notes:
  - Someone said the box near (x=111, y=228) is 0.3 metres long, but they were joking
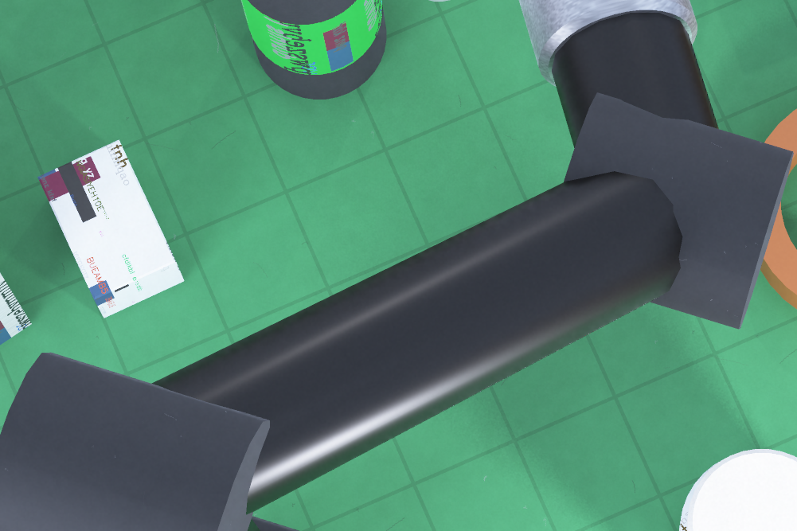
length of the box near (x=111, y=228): 0.07 metres.
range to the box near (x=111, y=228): 1.72 metres.
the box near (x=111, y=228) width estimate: 0.04 metres.
